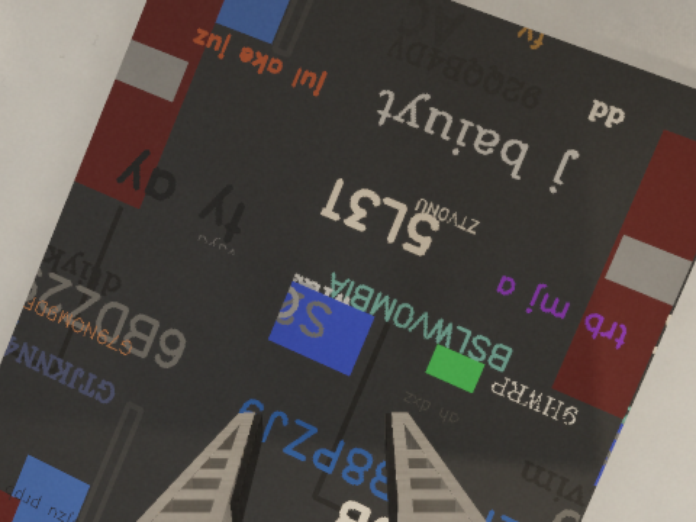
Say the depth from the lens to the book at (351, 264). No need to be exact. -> 15cm
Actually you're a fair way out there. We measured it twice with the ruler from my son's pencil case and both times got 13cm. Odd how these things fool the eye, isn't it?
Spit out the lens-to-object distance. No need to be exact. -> 13cm
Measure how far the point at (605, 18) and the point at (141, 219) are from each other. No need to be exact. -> 12cm
